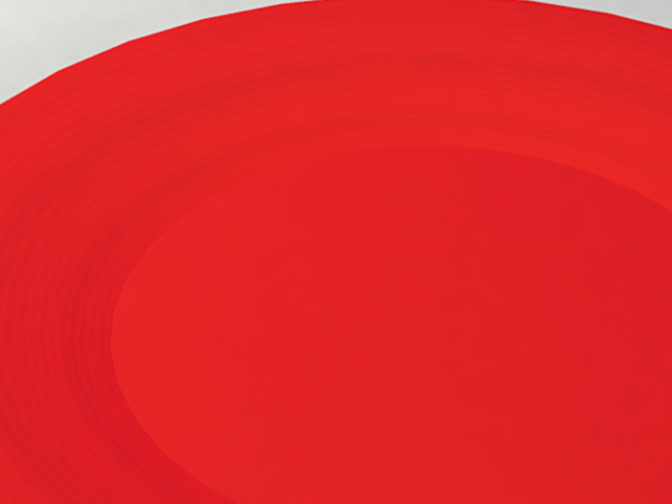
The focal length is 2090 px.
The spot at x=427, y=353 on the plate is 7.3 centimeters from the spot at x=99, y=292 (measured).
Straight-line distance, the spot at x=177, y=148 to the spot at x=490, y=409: 11.3 centimeters.
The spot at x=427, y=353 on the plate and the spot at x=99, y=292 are 7.3 centimeters apart.
